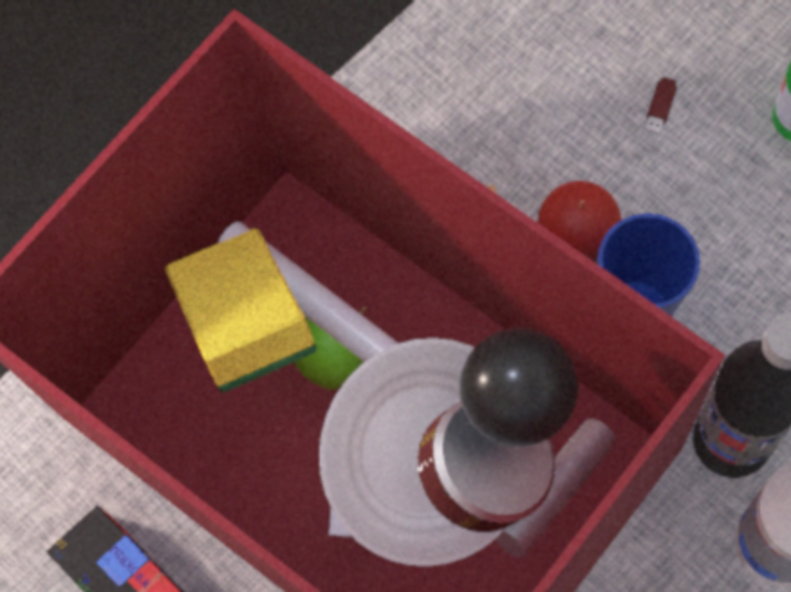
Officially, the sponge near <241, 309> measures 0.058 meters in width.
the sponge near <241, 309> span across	0.058 meters.
